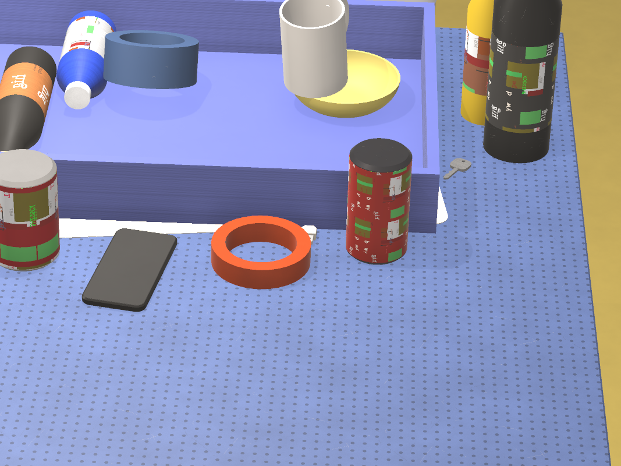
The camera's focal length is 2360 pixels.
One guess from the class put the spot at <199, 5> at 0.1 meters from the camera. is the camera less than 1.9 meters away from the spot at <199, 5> No.
